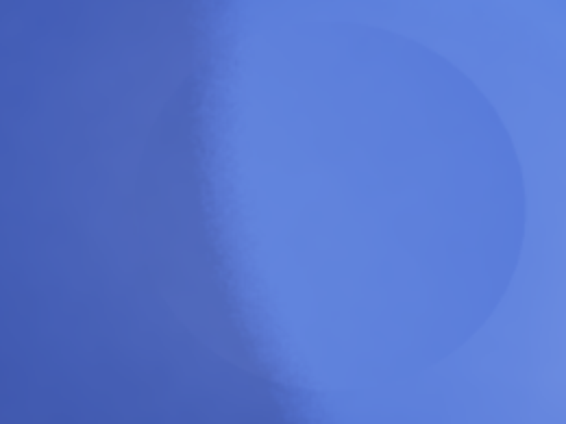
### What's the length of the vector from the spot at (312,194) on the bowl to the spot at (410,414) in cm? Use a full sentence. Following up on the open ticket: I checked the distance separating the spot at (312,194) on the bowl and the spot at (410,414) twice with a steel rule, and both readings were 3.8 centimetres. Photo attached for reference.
Between the spot at (312,194) on the bowl and the spot at (410,414), the distance is 3.8 centimetres.

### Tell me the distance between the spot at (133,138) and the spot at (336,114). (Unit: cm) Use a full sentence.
Between the spot at (133,138) and the spot at (336,114), the distance is 3 centimetres.

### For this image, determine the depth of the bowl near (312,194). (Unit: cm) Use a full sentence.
The distance from the camera to the bowl near (312,194) is 17.1 centimetres.

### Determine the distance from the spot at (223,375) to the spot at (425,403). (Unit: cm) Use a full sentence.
The direct distance between the spot at (223,375) and the spot at (425,403) works out to 3.1 centimetres.

